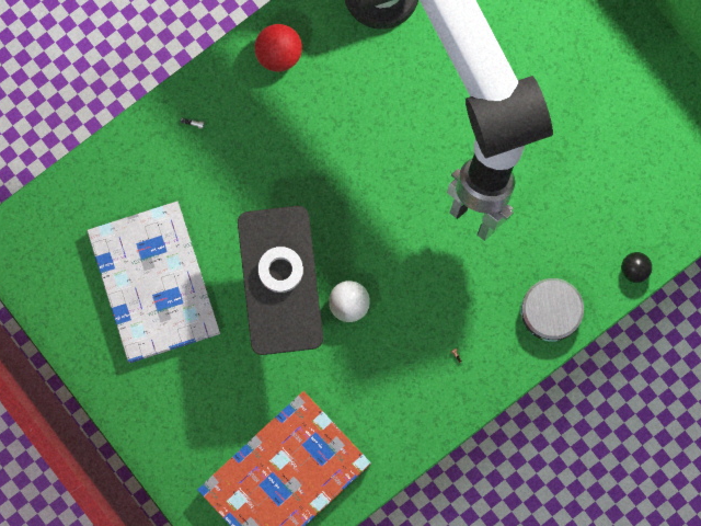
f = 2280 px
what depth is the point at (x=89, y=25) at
About 4 m
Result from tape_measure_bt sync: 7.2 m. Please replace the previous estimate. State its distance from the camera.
7.2 m
